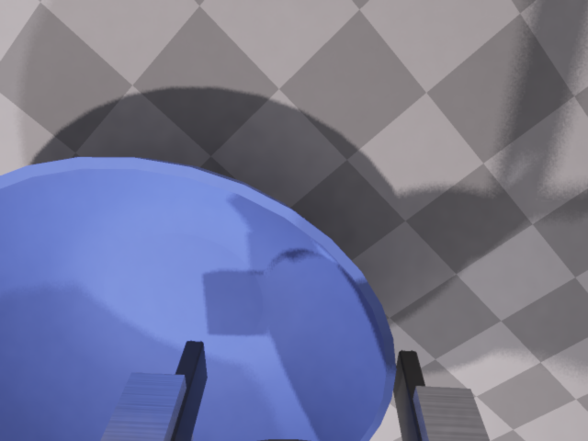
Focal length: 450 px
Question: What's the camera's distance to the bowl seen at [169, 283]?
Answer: Approx. 17.6cm

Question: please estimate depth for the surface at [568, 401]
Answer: Approx. 21.2cm

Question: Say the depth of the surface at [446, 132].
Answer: Approx. 14.8cm

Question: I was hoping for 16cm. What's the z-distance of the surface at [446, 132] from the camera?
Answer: Approx. 14.8cm

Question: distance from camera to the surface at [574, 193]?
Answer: Approx. 15.8cm

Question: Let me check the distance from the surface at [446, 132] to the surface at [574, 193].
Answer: Approx. 5.4cm

